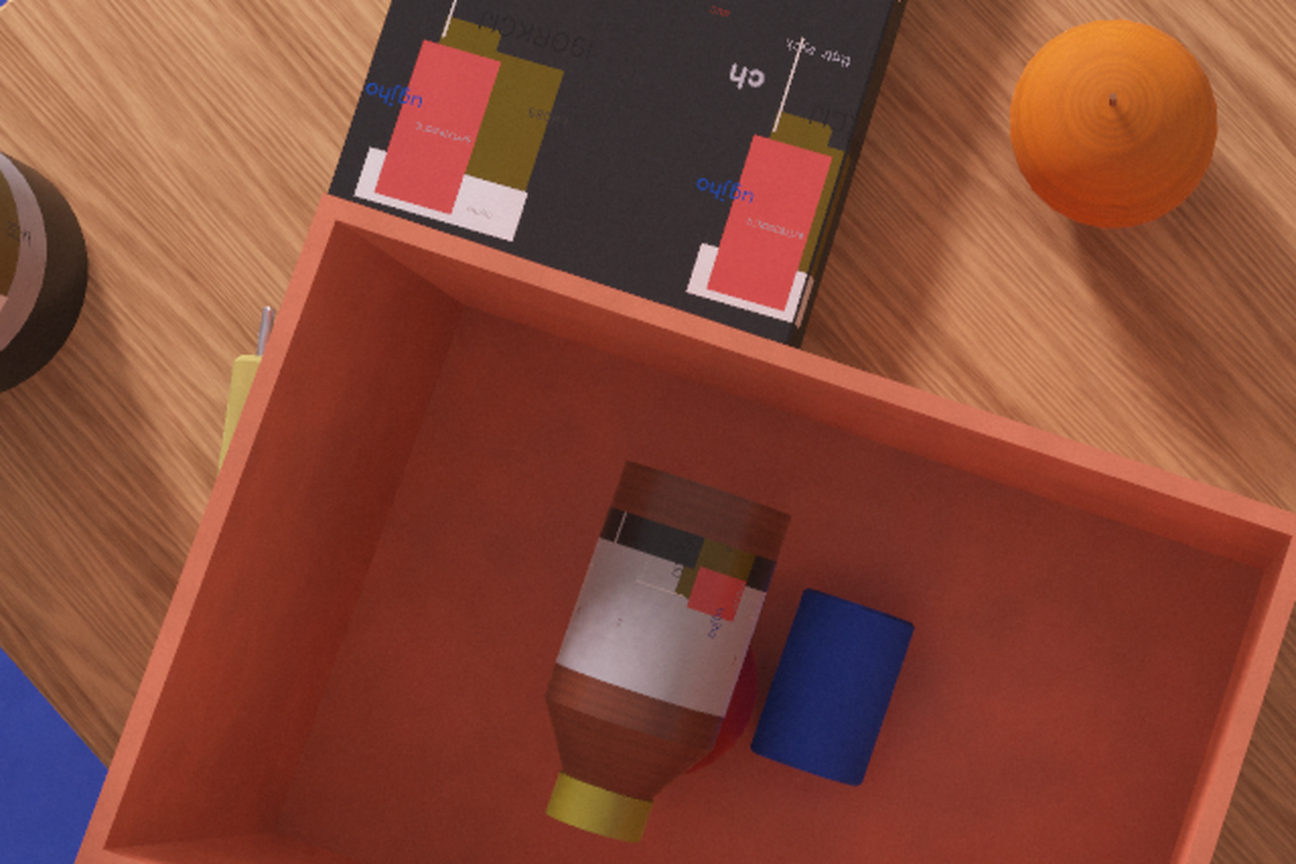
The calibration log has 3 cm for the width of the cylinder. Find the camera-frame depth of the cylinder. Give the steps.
Actual size ≈ 3.0 cm (your figure)
Opposite edges: (778, 670), (887, 706)
Size in pixels = √((887 − 778)² + (706 − 670)²) = 115 px
Focal length ≈ 2970 px
Depth = focal length × actual size / size in pixels = 2970 × 3.0 / 115 = 77.5 cm
